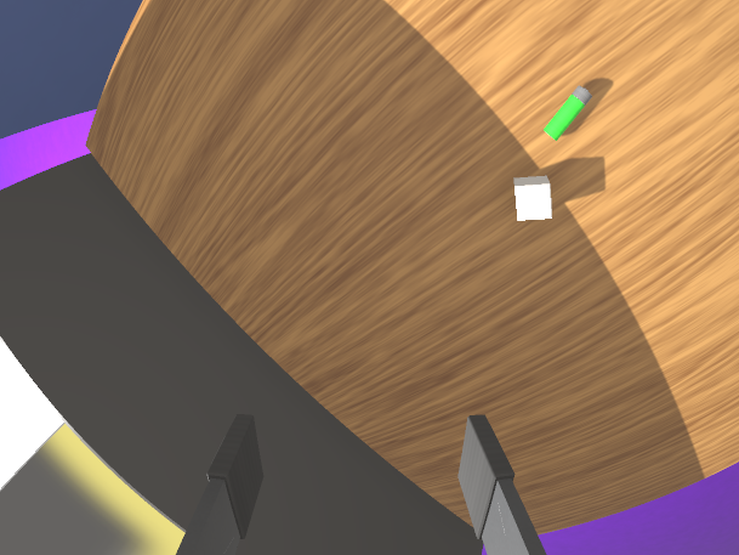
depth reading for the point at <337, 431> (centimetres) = 58.9
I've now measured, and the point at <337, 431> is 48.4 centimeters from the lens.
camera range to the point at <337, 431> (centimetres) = 48.4
